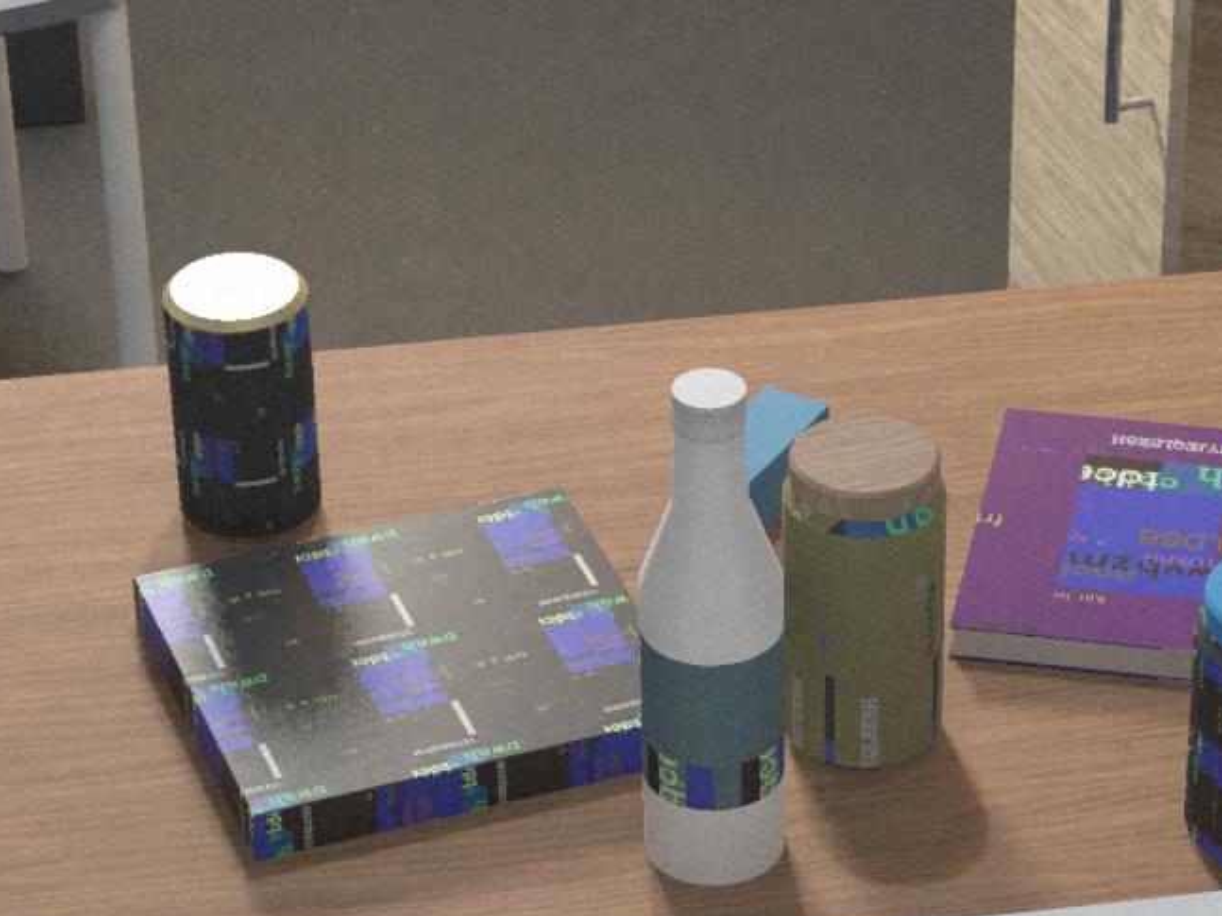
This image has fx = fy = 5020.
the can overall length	13 centimeters
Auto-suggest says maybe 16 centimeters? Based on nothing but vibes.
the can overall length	13 centimeters
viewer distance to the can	228 centimeters
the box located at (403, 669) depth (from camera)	221 centimeters
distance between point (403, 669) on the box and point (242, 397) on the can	16 centimeters
